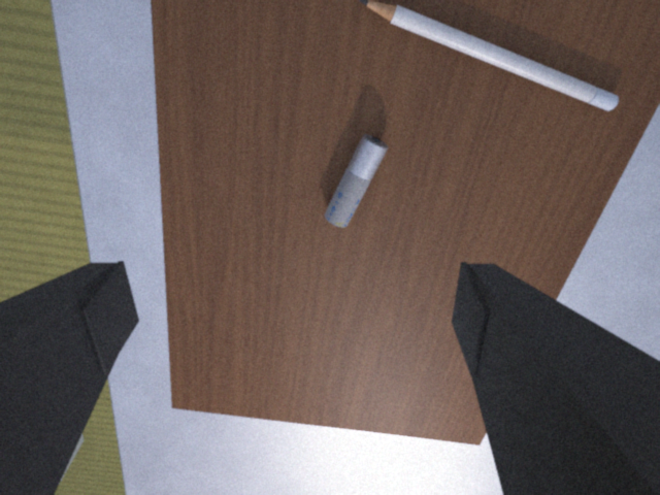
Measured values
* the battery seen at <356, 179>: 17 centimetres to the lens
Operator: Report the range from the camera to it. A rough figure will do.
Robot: The distance between the lens and the battery seen at <356, 179> is 17 centimetres.
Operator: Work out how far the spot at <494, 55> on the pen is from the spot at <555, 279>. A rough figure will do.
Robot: Straight-line distance, the spot at <494, 55> on the pen to the spot at <555, 279>: 11 centimetres.
